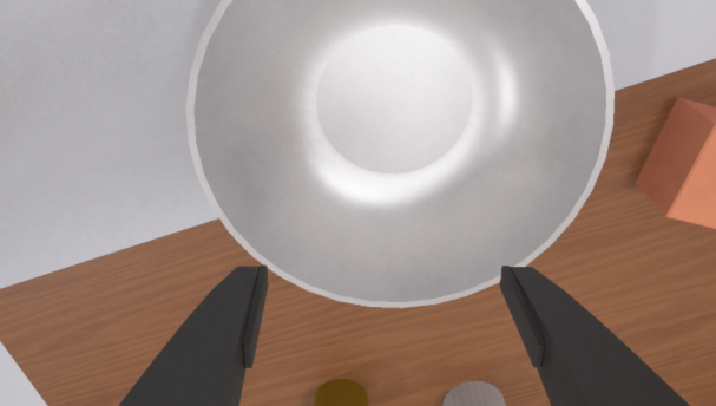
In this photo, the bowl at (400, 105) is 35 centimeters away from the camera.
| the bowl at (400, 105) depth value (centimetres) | 35 |
